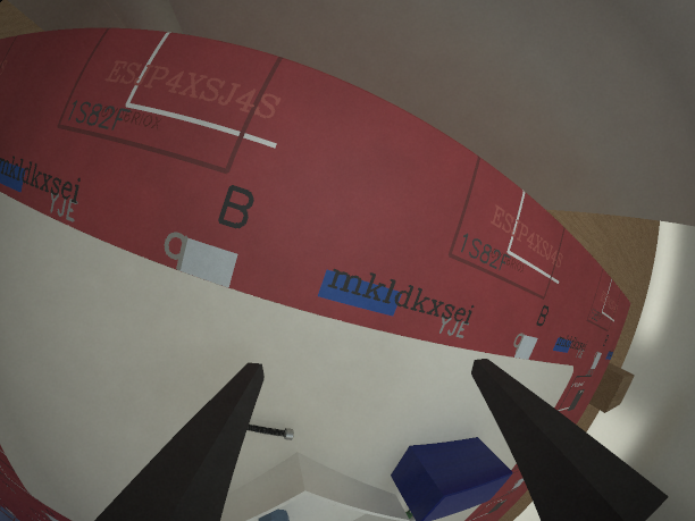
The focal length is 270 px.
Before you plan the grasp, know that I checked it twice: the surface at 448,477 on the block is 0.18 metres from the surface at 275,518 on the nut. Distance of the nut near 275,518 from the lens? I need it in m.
0.183

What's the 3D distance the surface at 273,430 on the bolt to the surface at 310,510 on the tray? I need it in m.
0.149

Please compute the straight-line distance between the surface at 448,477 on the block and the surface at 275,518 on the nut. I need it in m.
0.18

